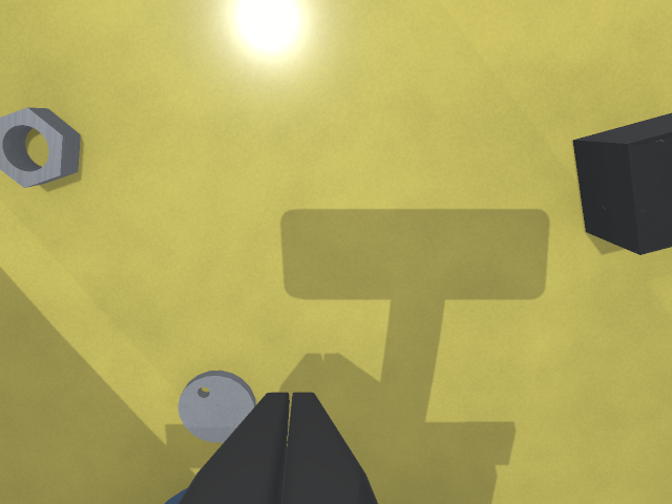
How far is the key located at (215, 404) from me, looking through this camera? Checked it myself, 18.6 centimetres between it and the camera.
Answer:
The key located at (215, 404) has a depth from the camera of 18.6 centimetres.
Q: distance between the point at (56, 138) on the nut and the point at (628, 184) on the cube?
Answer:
A straight line from the point at (56, 138) on the nut to the point at (628, 184) on the cube would be 17.5 centimetres long.
